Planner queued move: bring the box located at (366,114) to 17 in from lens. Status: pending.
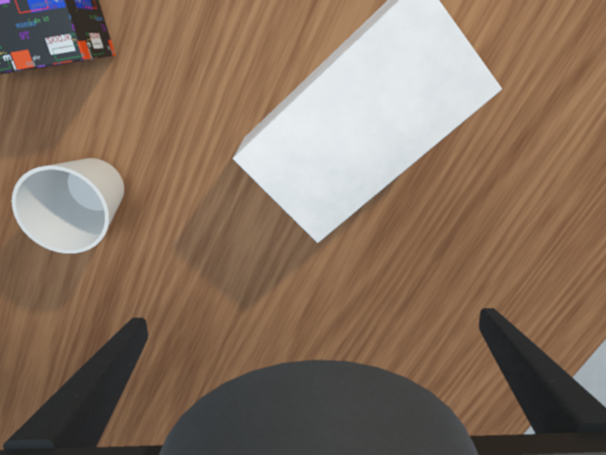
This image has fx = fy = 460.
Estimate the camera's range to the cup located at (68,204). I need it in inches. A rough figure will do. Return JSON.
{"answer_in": 19}
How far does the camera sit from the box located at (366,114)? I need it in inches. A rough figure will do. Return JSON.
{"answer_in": 15}
